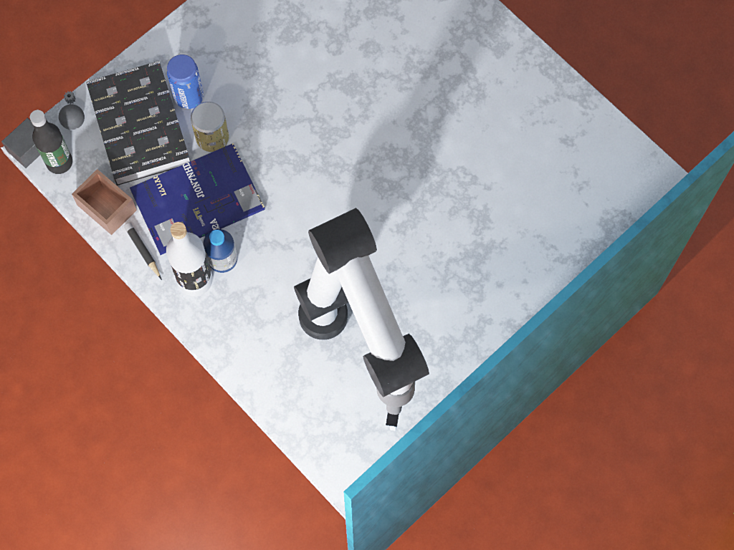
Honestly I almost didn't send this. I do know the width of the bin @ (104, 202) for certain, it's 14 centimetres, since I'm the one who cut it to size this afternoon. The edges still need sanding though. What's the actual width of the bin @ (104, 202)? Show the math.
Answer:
Actual size ≈ 14.0 cm (given)
So the width is 14.0 cm.
